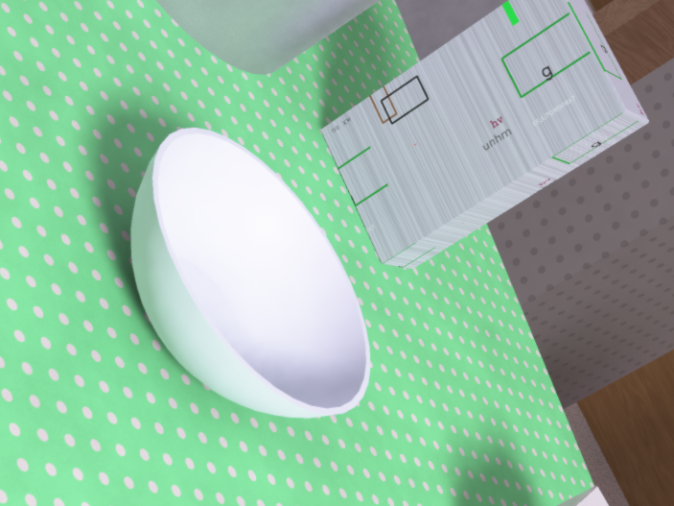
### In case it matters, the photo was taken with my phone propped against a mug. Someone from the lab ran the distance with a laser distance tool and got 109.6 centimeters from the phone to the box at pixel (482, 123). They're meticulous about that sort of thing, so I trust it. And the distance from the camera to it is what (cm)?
109.6 centimeters

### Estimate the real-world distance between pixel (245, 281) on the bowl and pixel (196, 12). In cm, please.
approx. 23.1 centimeters

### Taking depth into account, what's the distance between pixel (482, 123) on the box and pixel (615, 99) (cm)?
approx. 10 centimeters

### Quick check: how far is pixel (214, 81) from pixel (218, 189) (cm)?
approx. 17.5 centimeters

